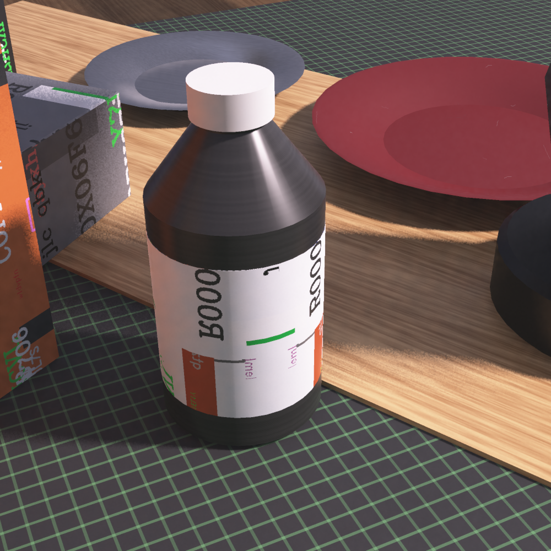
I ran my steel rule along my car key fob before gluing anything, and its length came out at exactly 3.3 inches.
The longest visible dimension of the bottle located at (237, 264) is 5.8 inches.
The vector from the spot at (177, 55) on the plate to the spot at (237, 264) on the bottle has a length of 17.2 inches.
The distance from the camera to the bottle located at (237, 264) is 11.9 inches.
